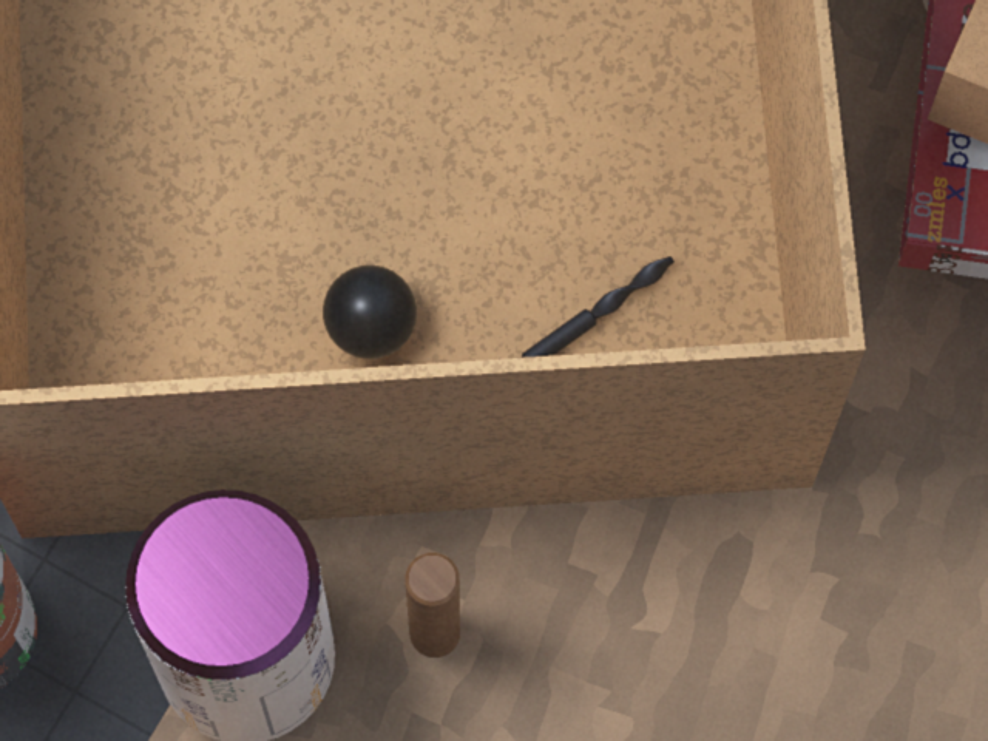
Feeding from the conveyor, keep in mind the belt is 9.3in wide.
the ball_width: 1.4in
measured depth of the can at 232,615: 41.8in
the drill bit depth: 47.8in
